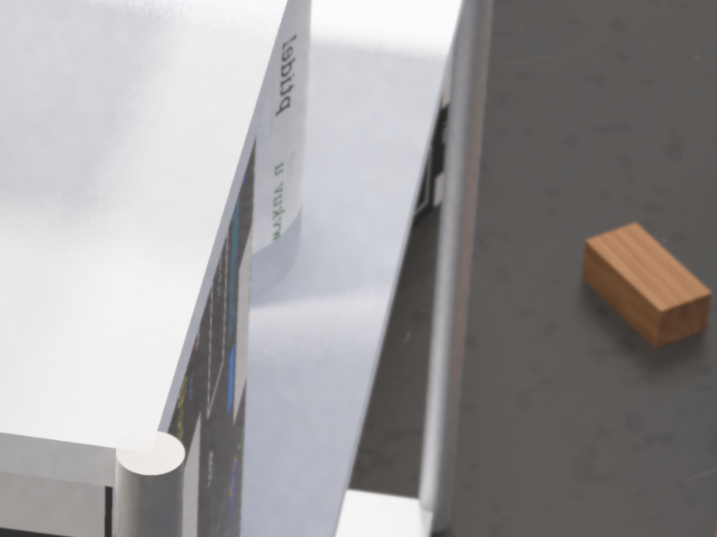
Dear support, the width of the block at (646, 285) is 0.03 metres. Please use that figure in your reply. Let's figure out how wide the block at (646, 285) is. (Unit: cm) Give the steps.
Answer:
True size: about 3.0 cm (as stated)
No estimate is needed, so the answer is 3.0 cm.
